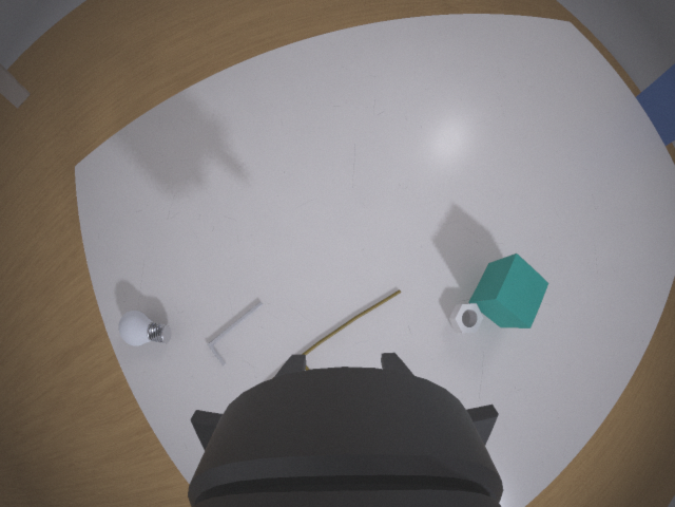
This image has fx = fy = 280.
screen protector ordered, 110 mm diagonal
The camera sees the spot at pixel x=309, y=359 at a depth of 225 mm.
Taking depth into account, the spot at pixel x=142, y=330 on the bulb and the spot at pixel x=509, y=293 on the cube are 308 mm apart.
